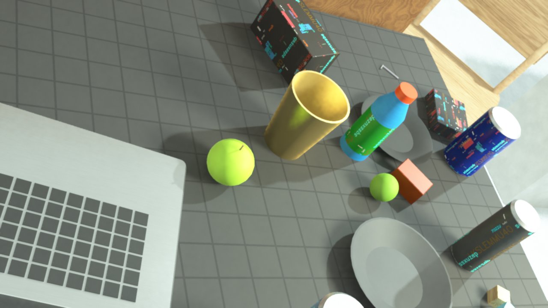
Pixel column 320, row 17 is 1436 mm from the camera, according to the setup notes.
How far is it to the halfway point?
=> 718 mm
